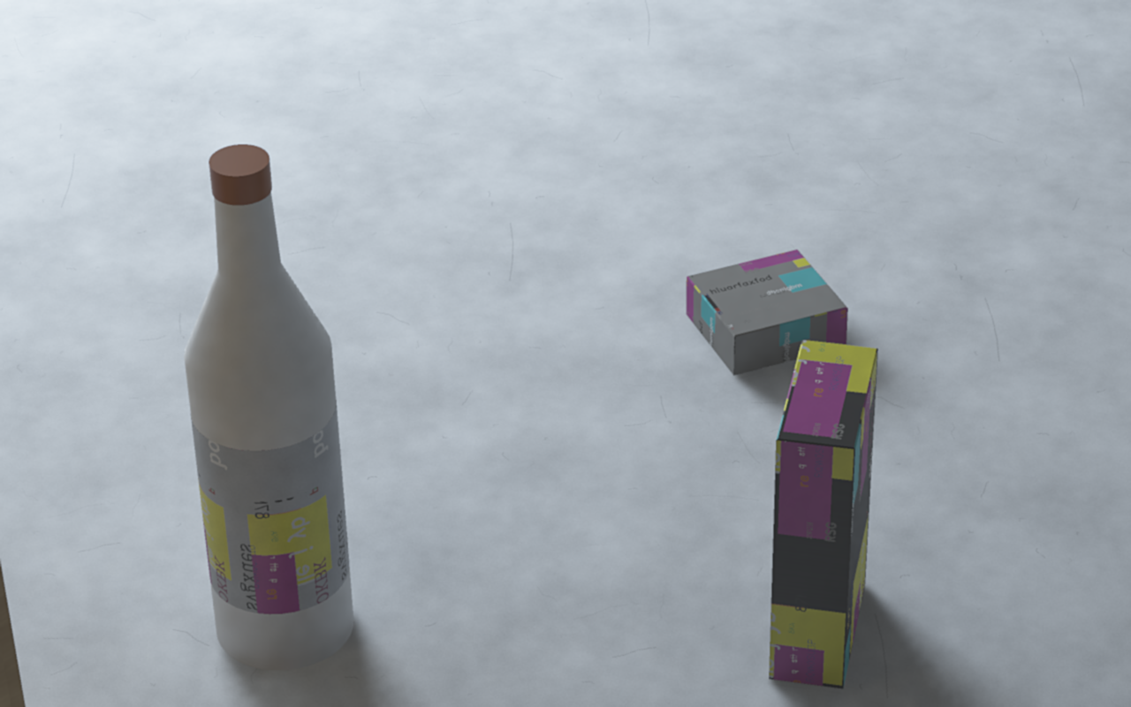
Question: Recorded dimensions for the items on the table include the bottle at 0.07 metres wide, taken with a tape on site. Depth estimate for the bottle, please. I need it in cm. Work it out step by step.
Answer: Real span ≈ 7.0 cm (given)
Opposite edges: (190, 413), (335, 400)
Apparent span = √((335 - 190)² + (413 - 400)²) = 146 px
Focal length ≈ 2890 px
Depth = focal length × real span / apparent span = 2890 × 7.0 / 146 = 138.6 cm
